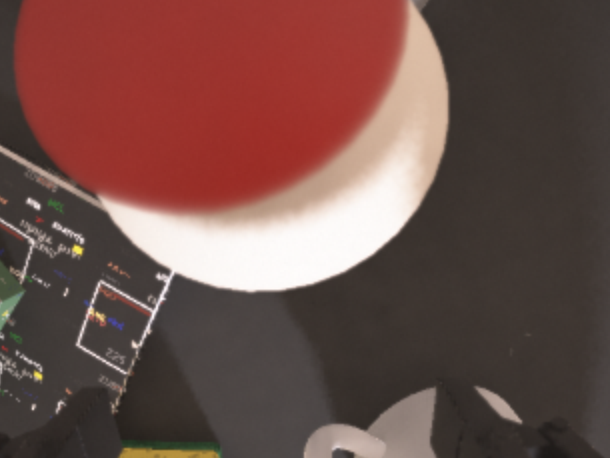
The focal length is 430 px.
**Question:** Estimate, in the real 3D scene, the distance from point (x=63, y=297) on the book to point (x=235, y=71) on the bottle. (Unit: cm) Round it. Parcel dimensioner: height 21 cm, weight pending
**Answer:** approx 16 cm

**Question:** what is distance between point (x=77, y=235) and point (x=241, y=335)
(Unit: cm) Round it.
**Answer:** About 8 cm apart.

